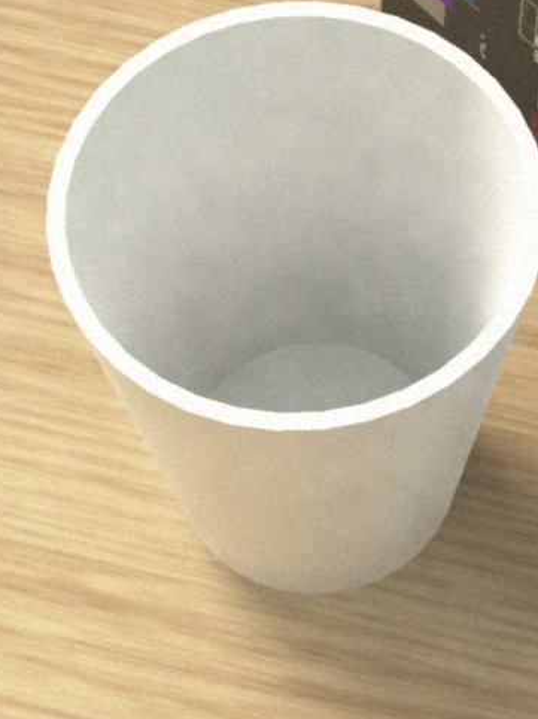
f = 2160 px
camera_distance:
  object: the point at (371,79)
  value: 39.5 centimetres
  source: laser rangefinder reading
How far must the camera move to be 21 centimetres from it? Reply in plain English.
That comes to 18.5 centimetres.

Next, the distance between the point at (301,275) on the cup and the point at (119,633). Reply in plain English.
I get 8.2 centimetres.

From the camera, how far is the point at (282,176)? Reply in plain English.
The depth is 42.1 centimetres.

